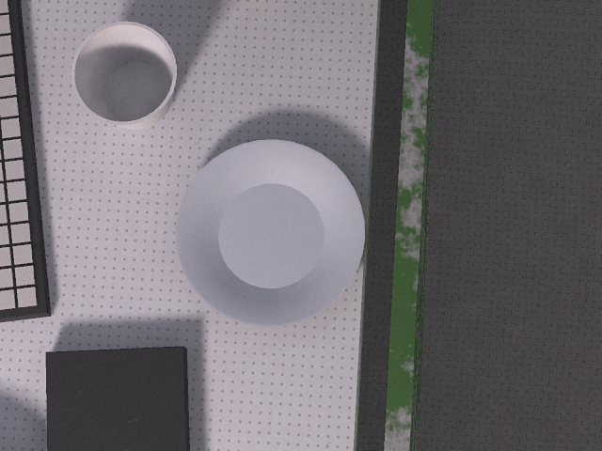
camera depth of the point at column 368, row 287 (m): 2.5
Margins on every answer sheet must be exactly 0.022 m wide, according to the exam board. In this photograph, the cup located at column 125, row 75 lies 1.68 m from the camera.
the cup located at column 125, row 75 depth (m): 1.68
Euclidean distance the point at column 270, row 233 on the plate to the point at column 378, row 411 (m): 0.64
